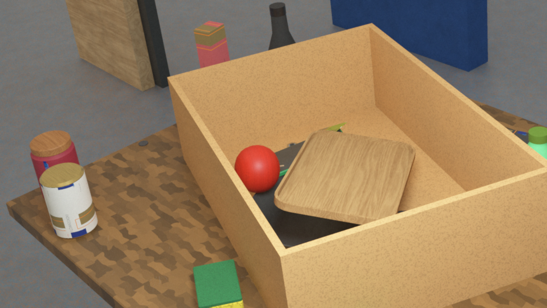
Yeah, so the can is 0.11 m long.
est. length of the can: 0.11 m
